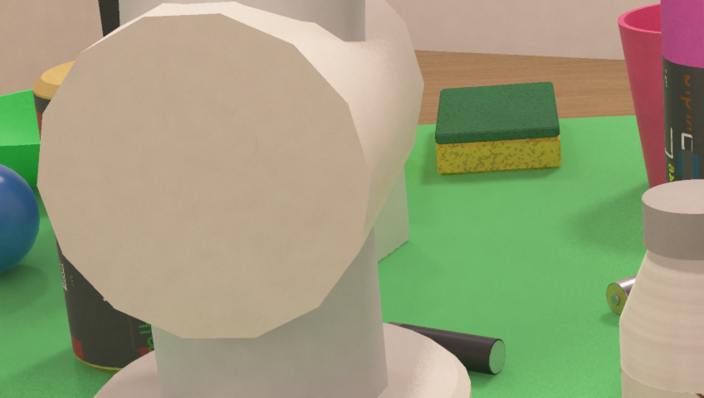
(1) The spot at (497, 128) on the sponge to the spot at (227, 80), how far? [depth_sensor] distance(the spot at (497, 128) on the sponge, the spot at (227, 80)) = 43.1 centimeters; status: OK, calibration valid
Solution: It's 43.1 centimeters.
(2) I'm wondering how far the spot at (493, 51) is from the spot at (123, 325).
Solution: I get 404.4 centimeters.
